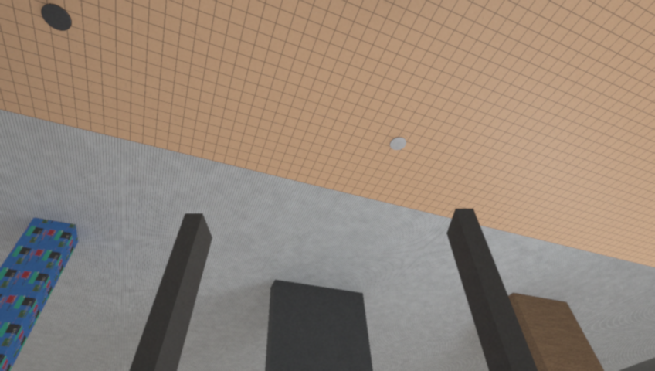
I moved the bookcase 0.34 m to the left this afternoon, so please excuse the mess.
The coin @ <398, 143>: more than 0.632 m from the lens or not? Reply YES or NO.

NO

